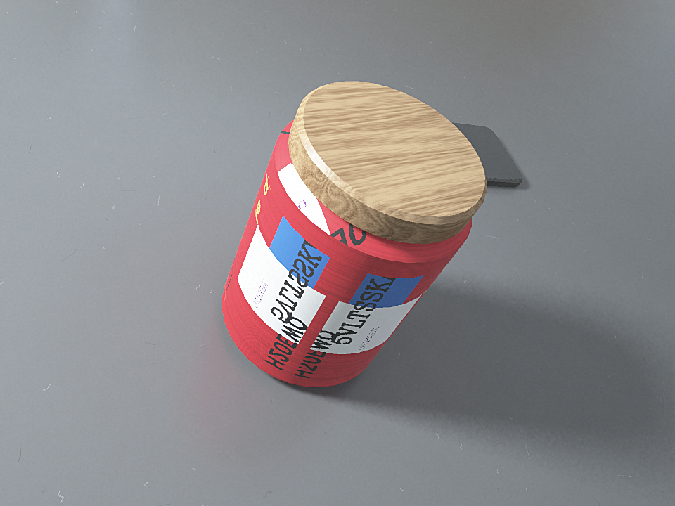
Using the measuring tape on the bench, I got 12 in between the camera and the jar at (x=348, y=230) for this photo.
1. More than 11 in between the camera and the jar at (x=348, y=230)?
yes
